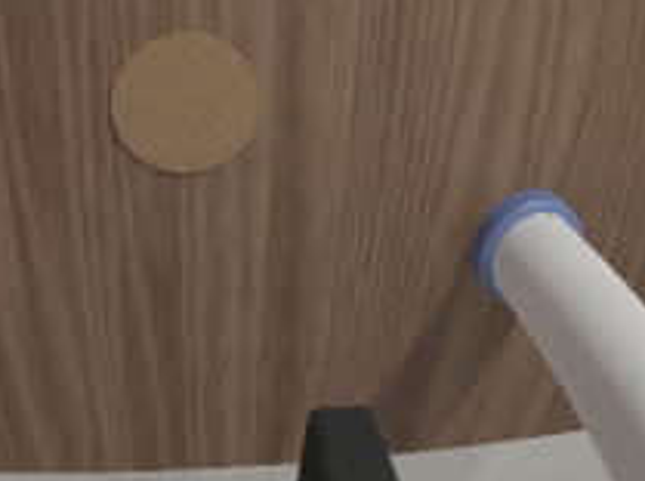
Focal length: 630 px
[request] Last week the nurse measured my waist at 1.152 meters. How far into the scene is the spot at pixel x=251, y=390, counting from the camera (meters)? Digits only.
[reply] 0.489
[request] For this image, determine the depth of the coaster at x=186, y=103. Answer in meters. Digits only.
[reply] 0.361
